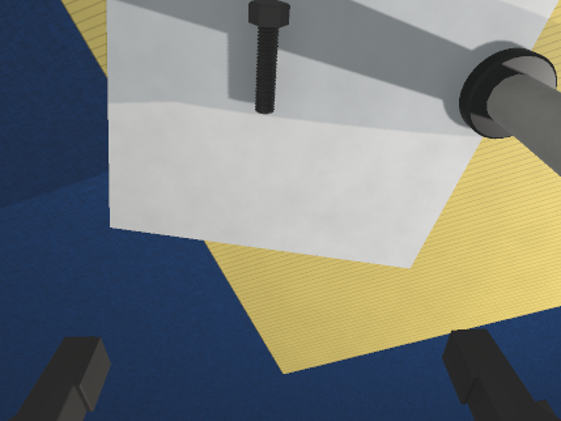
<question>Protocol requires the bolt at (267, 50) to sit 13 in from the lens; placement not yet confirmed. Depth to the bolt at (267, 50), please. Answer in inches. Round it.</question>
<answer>14</answer>
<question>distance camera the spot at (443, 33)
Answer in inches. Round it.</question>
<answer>15</answer>
